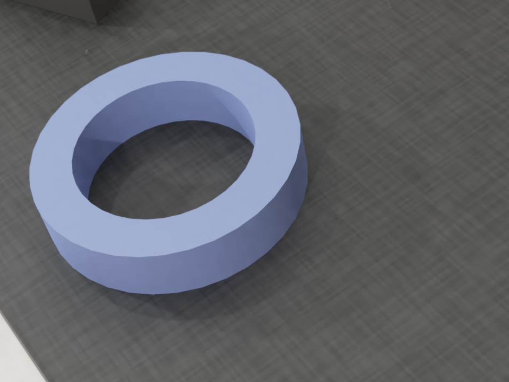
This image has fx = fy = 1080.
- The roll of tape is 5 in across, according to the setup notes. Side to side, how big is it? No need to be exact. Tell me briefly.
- The span of the roll of tape from edge to edge is 5 in.
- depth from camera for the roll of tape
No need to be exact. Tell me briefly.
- The z-distance from the camera to the roll of tape is 19 in.
